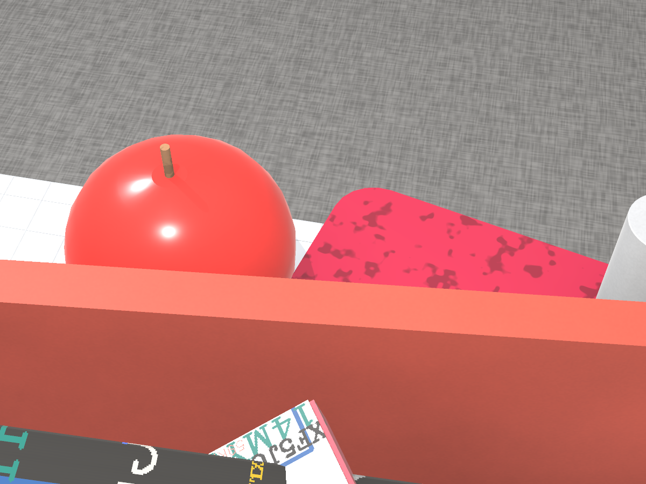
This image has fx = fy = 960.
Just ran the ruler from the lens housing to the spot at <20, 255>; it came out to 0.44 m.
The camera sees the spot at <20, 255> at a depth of 0.44 m.
